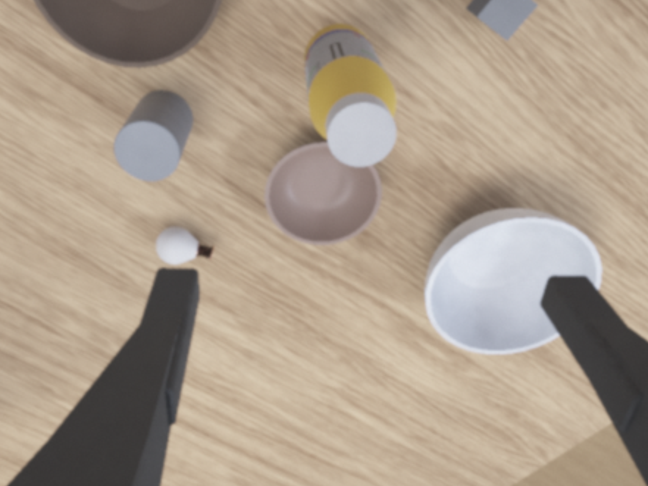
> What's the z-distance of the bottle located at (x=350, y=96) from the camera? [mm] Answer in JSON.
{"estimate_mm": 246}
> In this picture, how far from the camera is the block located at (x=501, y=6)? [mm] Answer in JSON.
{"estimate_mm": 315}
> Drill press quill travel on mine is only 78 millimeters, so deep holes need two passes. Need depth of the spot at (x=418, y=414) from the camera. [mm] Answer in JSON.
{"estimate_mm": 536}
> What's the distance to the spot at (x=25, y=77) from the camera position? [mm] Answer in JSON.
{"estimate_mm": 339}
